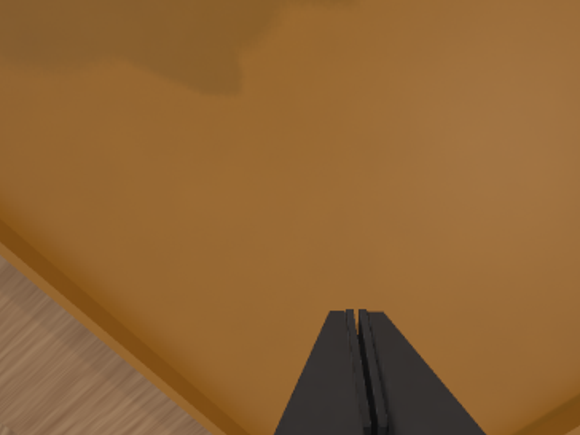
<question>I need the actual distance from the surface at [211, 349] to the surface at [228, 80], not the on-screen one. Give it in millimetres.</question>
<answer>approx. 91 mm</answer>
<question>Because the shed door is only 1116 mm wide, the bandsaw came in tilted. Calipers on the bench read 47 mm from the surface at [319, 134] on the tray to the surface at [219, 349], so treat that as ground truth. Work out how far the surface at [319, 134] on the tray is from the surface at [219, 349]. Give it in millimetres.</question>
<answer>47 mm</answer>
